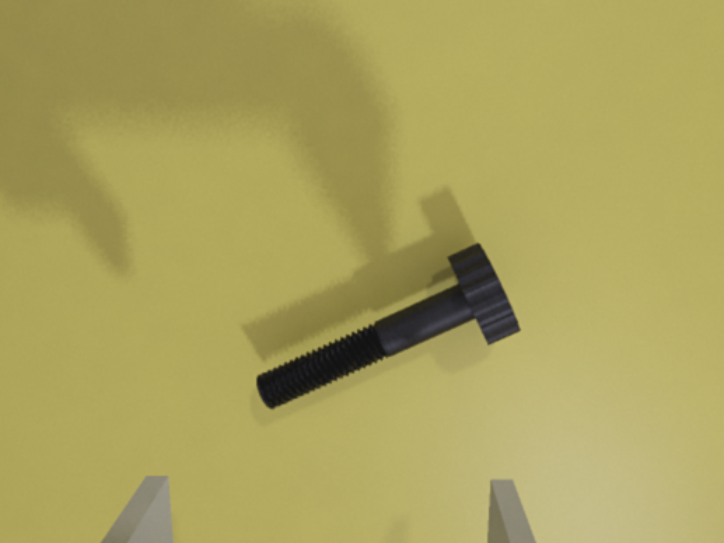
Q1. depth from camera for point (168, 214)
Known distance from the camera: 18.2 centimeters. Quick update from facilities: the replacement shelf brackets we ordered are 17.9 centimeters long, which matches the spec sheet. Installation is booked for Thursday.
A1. It's 18.2 centimeters, as stated.

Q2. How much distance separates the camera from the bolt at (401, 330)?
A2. That's 16.9 centimeters.

